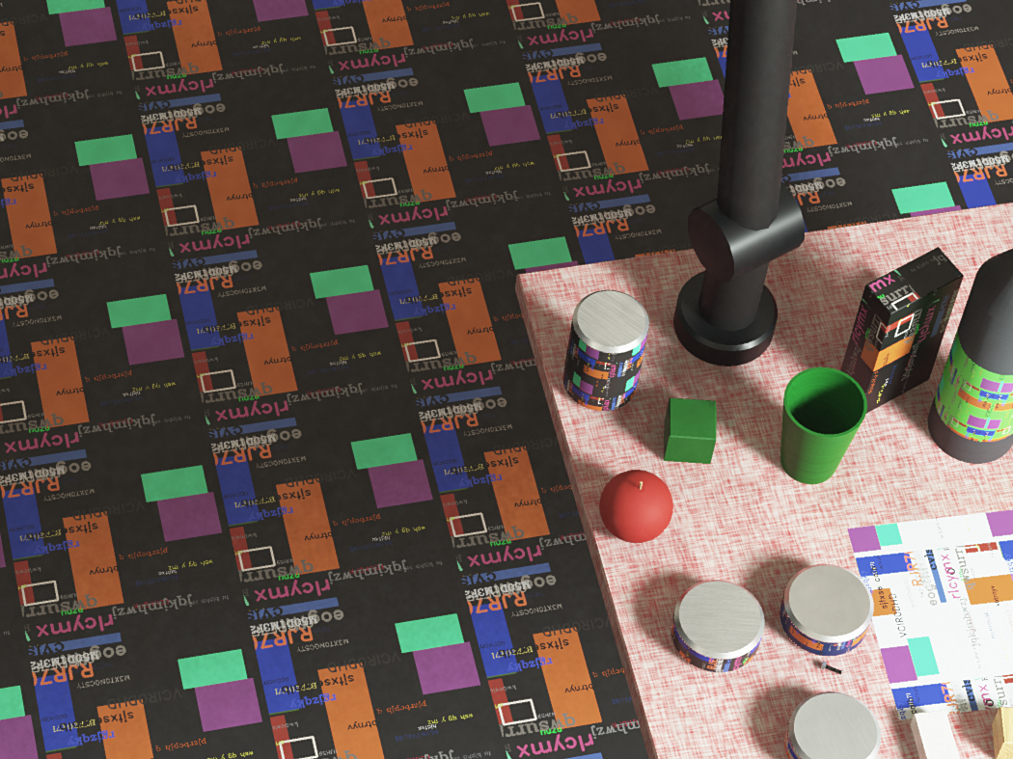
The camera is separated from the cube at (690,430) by 3.1 m.
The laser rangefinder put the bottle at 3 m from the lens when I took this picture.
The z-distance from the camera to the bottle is 3 m.
